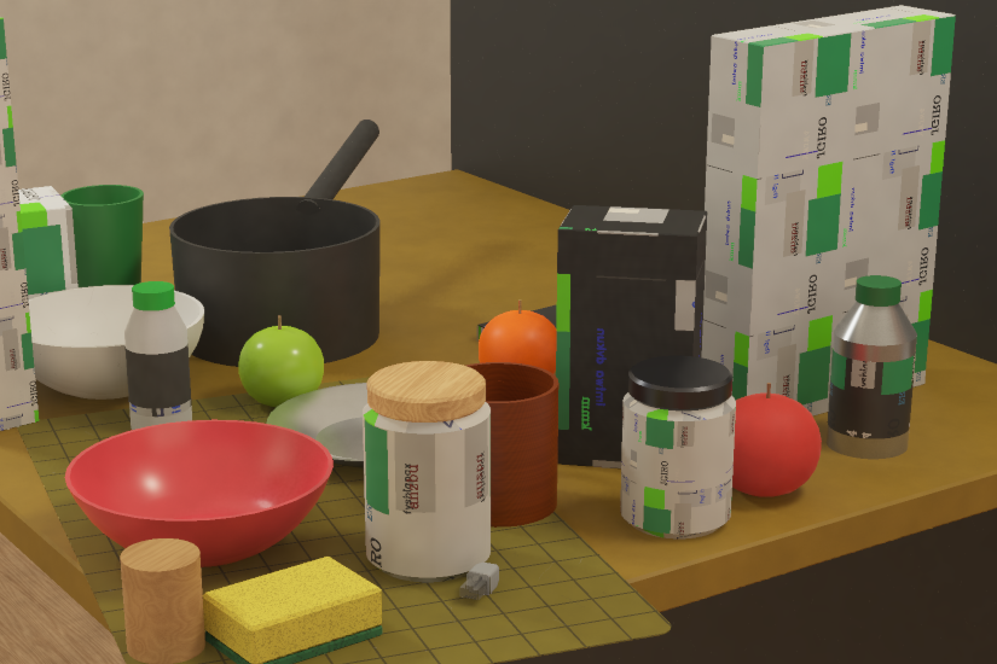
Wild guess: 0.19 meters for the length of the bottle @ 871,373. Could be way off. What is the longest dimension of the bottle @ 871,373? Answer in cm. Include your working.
Distance ≈ 141.1 cm
Endpoints: (866, 458), (879, 275)
Span in the image = √((879 − 866)² + (458 − 275)²) = 183 px
Focal length ≈ 2060 px
Real span = distance × span in the image ÷ focal length = 141.1 × 183 ÷ 2060 = 12.5 cm
